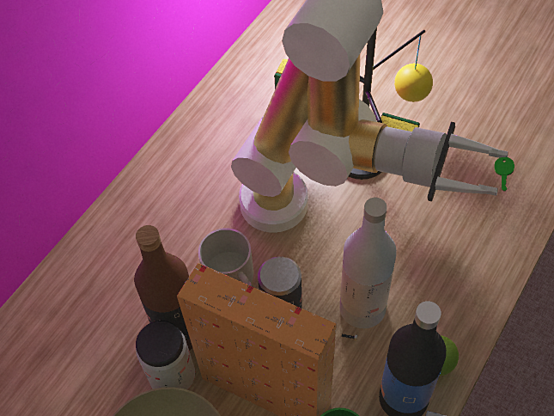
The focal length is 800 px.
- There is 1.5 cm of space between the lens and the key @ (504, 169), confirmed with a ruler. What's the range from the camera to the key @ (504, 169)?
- That 1.5 cm doesn't fit this picture. I'd estimate 104.7 cm.
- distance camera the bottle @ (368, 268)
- 112.1 cm
